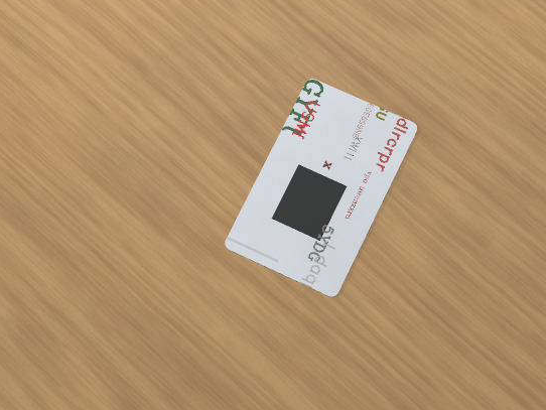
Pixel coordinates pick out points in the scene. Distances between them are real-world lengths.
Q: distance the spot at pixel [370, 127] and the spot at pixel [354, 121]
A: 0.8 cm
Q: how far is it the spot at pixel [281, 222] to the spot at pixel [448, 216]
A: 7.2 cm
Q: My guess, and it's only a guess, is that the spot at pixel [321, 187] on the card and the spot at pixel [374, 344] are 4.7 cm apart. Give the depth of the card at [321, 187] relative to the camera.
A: 58.5 cm
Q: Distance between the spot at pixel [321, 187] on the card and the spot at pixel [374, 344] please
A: 7.2 cm
